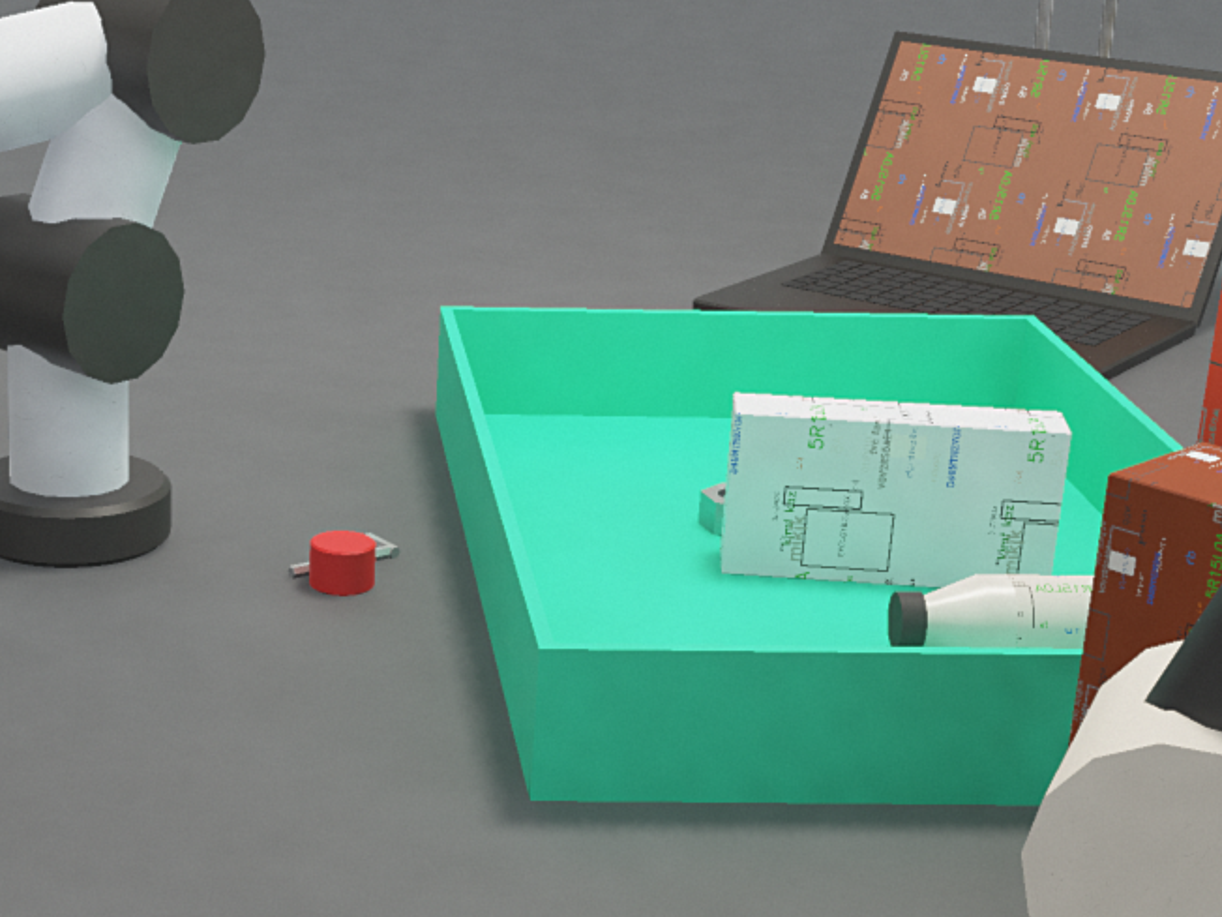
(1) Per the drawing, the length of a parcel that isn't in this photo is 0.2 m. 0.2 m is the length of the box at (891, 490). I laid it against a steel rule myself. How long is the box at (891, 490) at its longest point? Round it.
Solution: 0.2 m.
